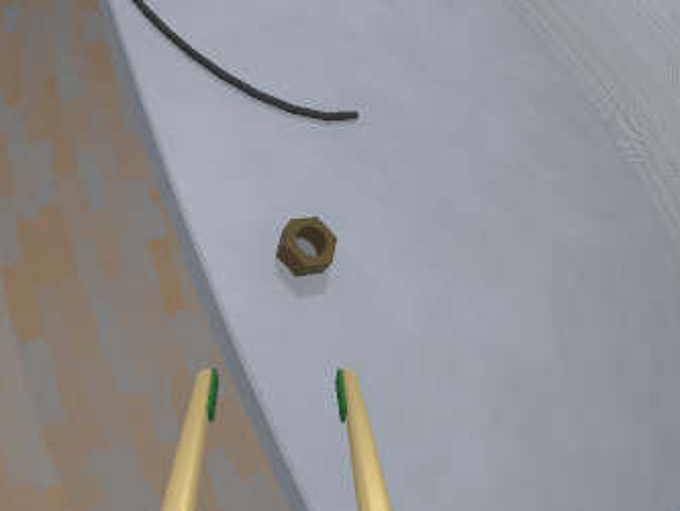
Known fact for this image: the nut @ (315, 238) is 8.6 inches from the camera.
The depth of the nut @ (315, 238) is 8.6 inches.
